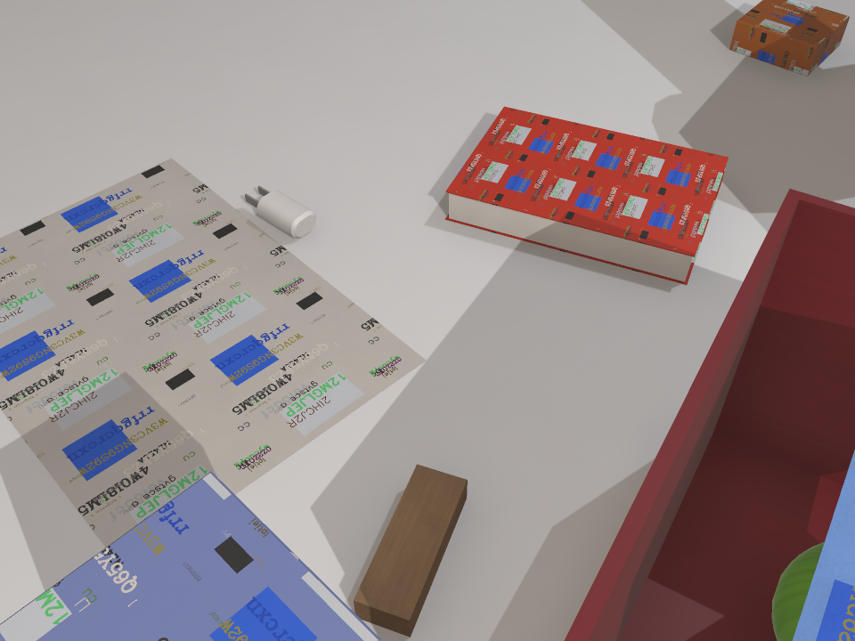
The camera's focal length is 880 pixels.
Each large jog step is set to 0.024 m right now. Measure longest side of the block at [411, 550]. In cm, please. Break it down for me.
Depth ≈ 44.4 cm
Edges: (379, 625), (441, 472)
Apparent size = √((441 − 379)² + (625 − 472)²) = 165 px
Real size = depth × apparent size / focal length = 44.4 × 165 / 880 = 8.3 cm
